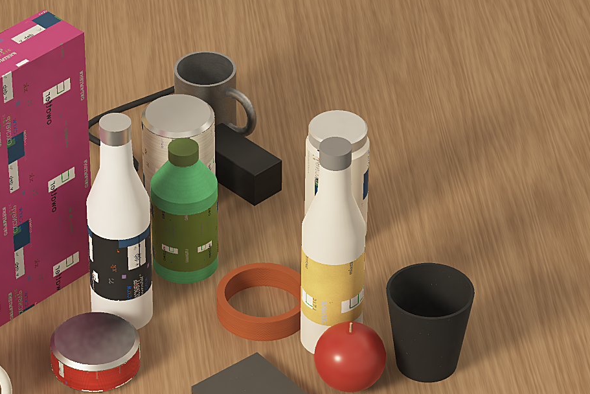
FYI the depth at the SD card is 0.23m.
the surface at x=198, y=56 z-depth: 2.87m
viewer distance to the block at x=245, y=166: 2.78m
